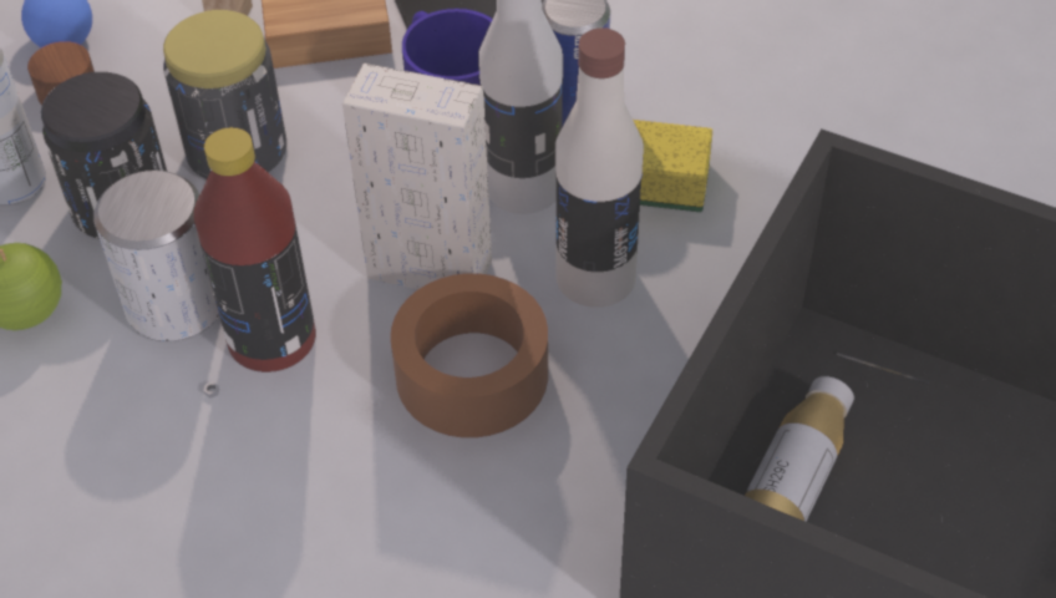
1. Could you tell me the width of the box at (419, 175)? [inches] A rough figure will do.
4 in
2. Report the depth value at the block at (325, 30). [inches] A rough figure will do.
52 in
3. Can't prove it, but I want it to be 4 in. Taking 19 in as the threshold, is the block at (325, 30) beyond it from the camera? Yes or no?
yes
